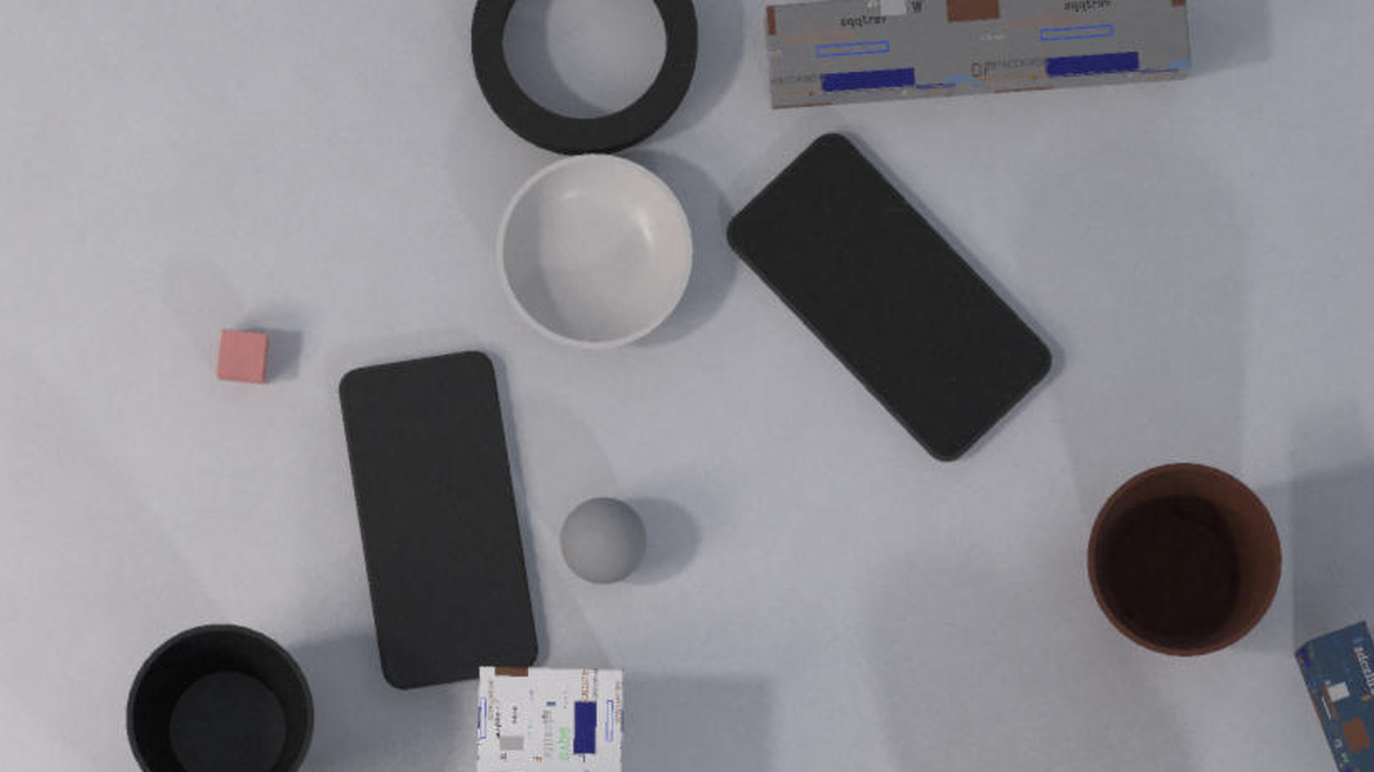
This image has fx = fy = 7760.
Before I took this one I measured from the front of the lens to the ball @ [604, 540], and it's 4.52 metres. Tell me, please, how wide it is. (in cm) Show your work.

Depth = 452.0 cm (your figure)
Opposite edges: (560, 541), (646, 541)
Apparent span = 646 - 560 = 86 px
True span = depth * apparent span / focal length = 452.0 * 86 / 7760 = 5.0 cm
